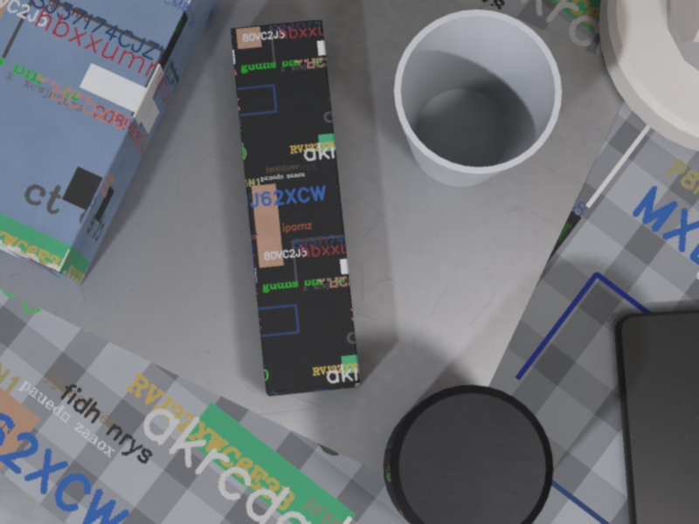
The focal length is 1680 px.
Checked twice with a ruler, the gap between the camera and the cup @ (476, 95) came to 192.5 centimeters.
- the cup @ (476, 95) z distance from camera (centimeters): 192.5
